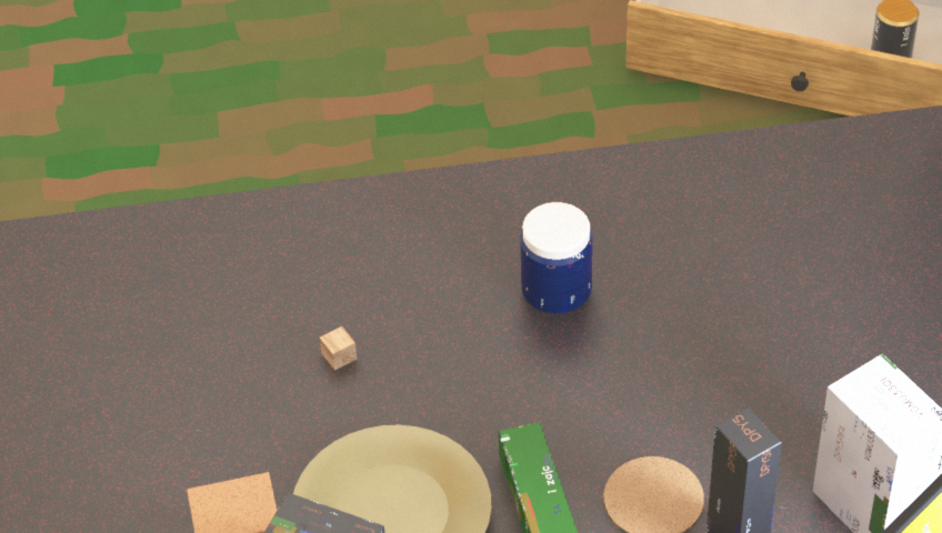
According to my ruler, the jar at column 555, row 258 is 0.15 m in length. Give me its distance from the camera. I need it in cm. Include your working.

Physical size = 15.0 cm (as stated)
Edges: (555, 202), (555, 312)
Size in pixels = 312 - 202 = 110 px
Focal length ≈ 2220 px
Depth = focal length * physical size / size in pixels = 2220 * 15.0 / 110 = 302.7 cm
